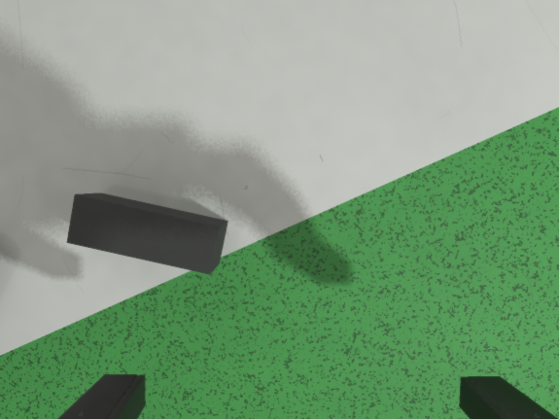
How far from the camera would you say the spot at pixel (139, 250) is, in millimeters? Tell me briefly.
Maybe 143 mm.

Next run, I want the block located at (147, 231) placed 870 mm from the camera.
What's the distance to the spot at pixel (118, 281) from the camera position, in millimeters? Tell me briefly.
166 mm or so.

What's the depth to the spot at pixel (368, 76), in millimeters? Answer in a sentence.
It's 158 mm away.

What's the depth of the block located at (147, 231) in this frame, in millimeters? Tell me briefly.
About 143 mm from the camera.

